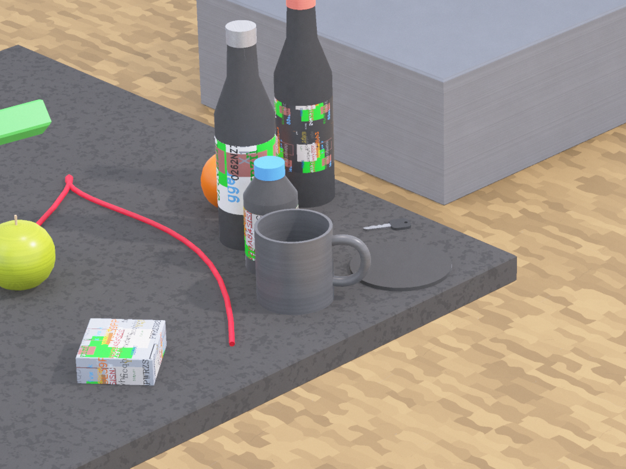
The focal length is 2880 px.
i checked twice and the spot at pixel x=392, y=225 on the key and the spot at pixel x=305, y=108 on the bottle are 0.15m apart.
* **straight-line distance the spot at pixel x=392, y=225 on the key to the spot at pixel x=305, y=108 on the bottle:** 0.15m
